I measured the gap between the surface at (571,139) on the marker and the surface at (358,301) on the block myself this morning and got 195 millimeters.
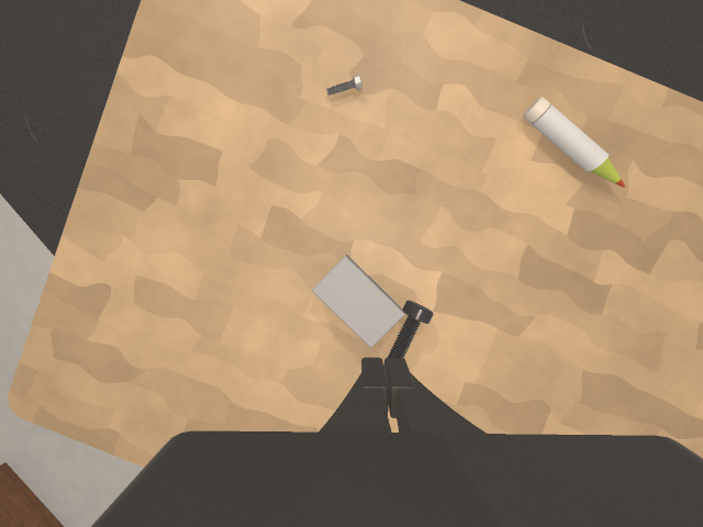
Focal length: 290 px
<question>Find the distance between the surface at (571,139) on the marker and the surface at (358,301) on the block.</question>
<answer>195 millimeters</answer>
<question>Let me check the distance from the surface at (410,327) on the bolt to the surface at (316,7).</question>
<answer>It comes to 257 millimeters.</answer>
